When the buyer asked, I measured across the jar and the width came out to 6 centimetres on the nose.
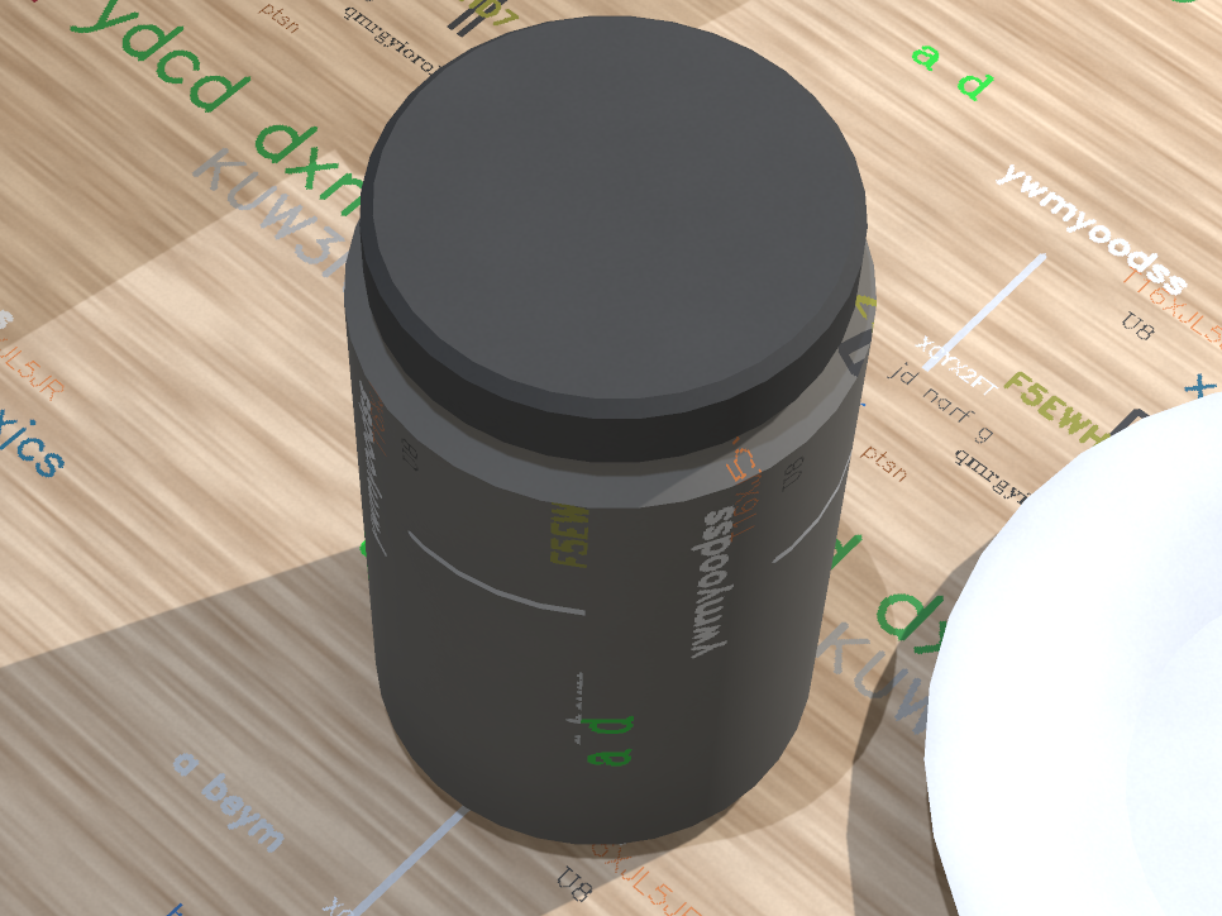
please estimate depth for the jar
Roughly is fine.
The camera is 31 centimetres from the jar.
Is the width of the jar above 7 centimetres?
No.
